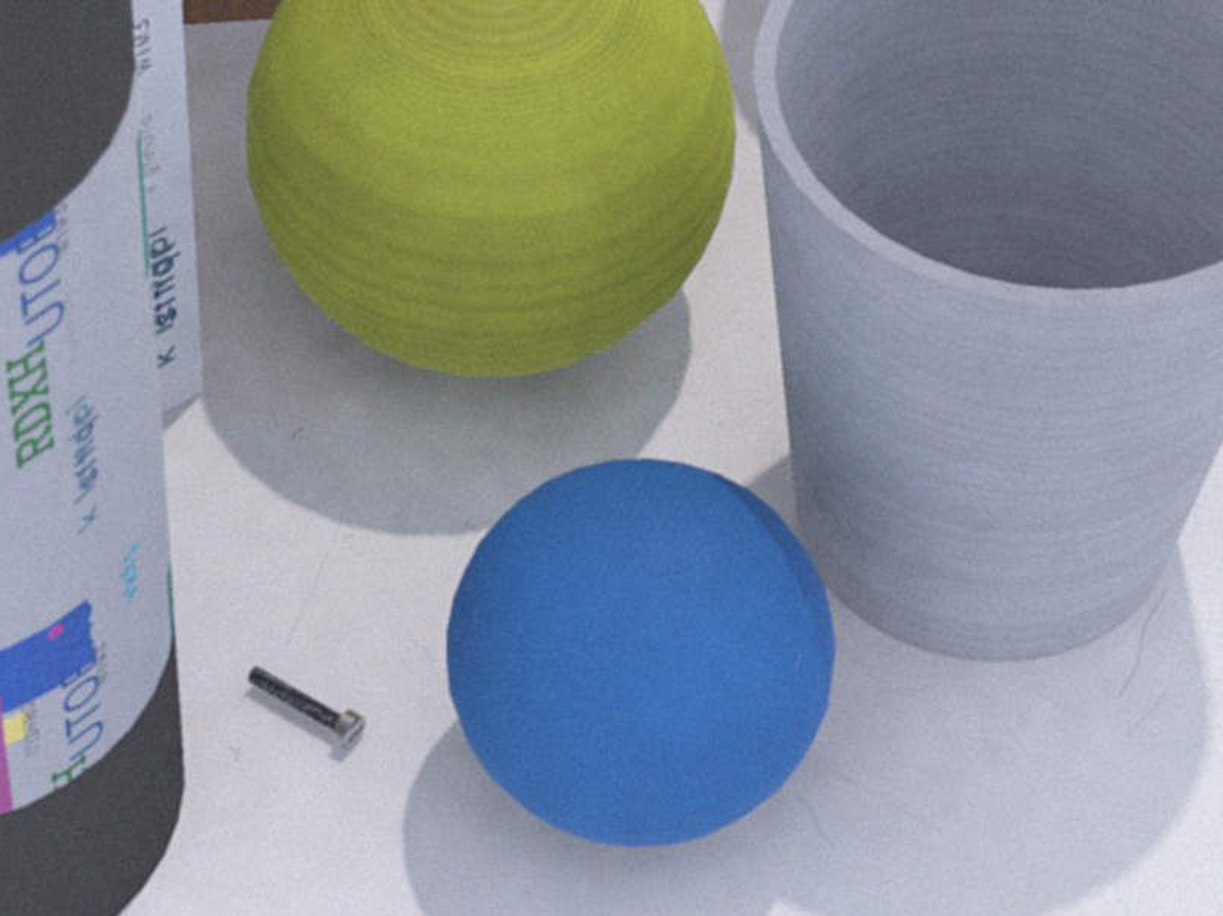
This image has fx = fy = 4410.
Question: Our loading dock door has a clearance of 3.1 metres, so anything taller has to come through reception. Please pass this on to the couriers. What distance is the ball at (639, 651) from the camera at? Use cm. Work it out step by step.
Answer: Real size ≈ 5.6 cm
Edges: (446, 652), (834, 652)
Size in the image = 834 - 446 = 388 px
Depth = focal length · real size / size in the image = 4410 · 5.6 / 388 = 63.6 cm
